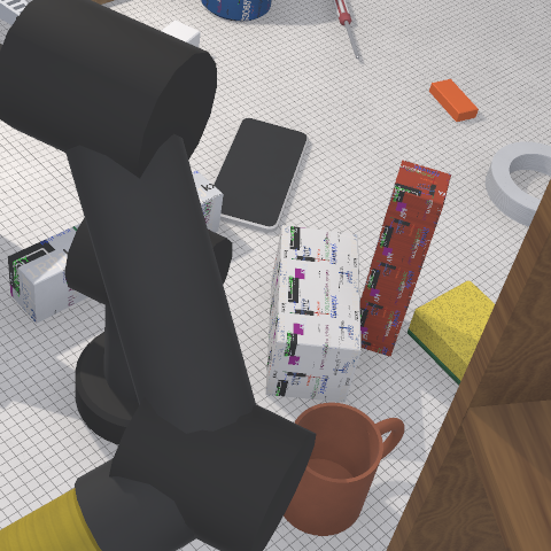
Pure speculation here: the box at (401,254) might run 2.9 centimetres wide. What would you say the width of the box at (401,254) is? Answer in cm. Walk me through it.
Distance ≈ 83.2 cm
Edge pixels: (375, 251), (422, 266)
Apparent size = √((422 - 375)² + (266 - 251)²) = 49 px
Focal length ≈ 1020 px
Actual size = distance × apparent size / focal length = 83.2 × 49 / 1020 = 4.0 cm
